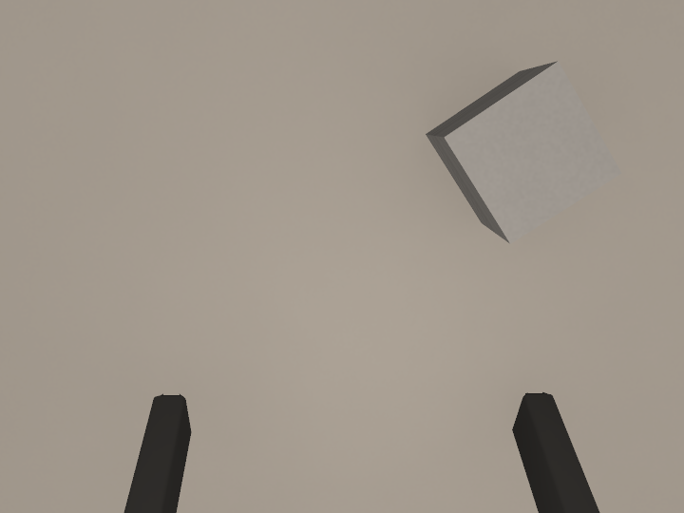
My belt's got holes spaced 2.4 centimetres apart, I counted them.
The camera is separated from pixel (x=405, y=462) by 13 centimetres.
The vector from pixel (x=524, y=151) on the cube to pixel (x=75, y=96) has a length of 8 centimetres.
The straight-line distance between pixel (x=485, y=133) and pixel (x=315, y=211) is 4 centimetres.
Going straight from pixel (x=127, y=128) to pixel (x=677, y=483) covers 14 centimetres.
